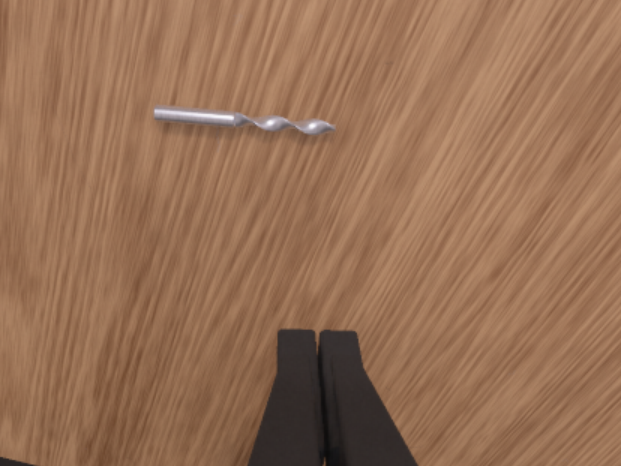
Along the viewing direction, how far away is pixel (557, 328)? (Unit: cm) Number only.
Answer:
22.4
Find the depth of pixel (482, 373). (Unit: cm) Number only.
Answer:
23.8
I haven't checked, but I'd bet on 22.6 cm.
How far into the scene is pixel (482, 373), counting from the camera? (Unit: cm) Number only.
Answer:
23.8
